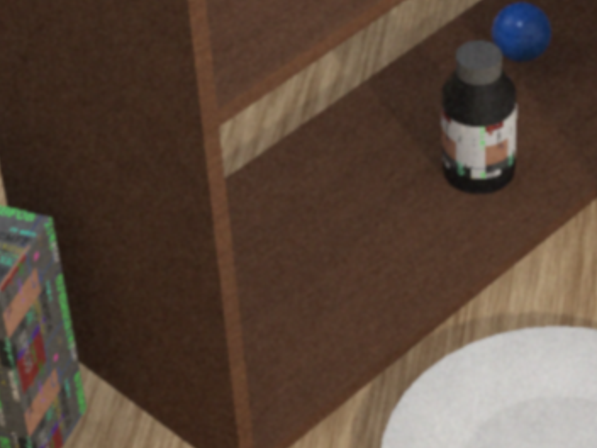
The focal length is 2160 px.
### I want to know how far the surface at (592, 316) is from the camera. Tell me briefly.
Approximately 138.7 cm.

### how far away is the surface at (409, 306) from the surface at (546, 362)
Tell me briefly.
My estimate is 10 cm.

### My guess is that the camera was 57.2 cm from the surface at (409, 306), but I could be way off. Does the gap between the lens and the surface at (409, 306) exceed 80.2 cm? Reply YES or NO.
YES

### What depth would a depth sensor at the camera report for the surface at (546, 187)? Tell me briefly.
I'd say 146.2 cm.

